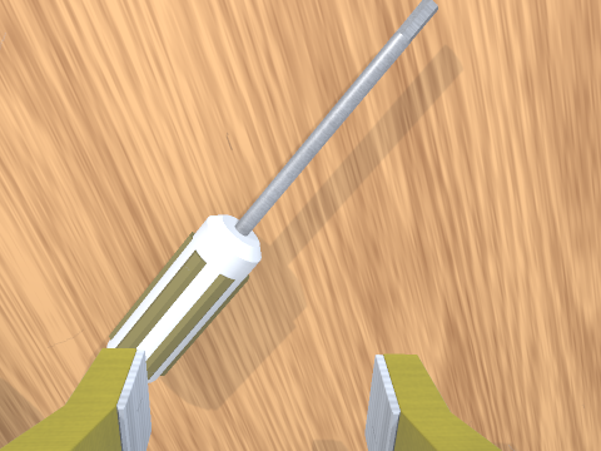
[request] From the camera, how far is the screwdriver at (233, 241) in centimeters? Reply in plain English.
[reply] The depth of the screwdriver at (233, 241) is 14 cm.
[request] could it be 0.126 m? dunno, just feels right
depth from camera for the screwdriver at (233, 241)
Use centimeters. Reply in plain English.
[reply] The camera sees the screwdriver at (233, 241) at a depth of 14 cm.
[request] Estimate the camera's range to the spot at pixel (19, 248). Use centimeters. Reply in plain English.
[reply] The camera is separated from the spot at pixel (19, 248) by 15.7 cm.
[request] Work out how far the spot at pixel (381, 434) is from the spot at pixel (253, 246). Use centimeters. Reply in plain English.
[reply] The direct distance between the spot at pixel (381, 434) and the spot at pixel (253, 246) works out to 6 cm.
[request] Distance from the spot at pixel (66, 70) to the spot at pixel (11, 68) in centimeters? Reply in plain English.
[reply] The direct distance between the spot at pixel (11, 68) and the spot at pixel (66, 70) works out to 1.5 cm.
